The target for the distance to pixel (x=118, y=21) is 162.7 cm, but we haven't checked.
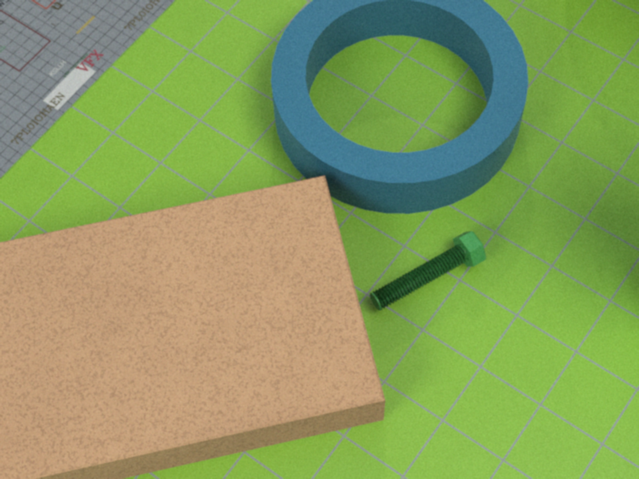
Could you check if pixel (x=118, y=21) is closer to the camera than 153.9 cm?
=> Yes
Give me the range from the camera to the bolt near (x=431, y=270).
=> About 45.4 cm
